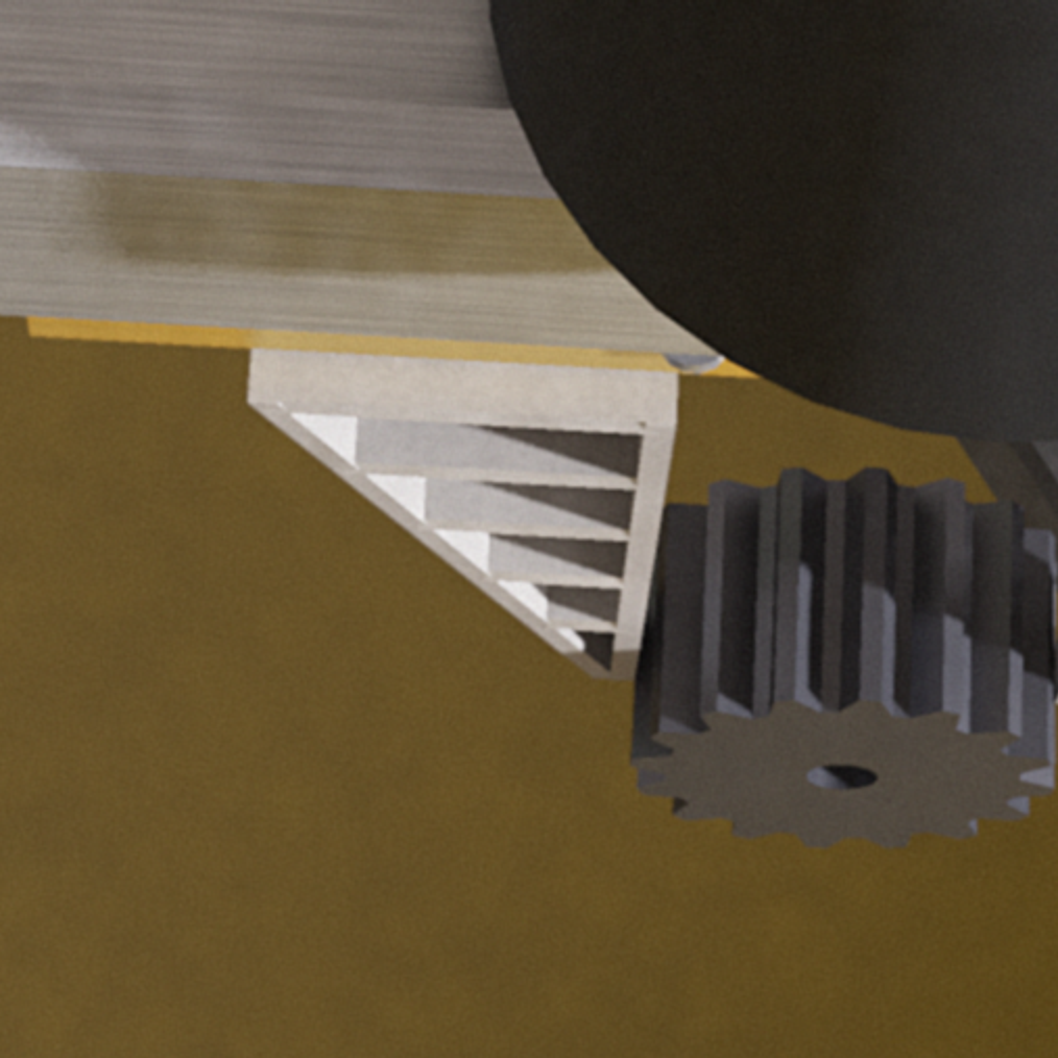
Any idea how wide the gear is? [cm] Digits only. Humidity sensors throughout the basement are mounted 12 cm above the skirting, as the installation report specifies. 3.5
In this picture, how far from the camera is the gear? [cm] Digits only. 39.8
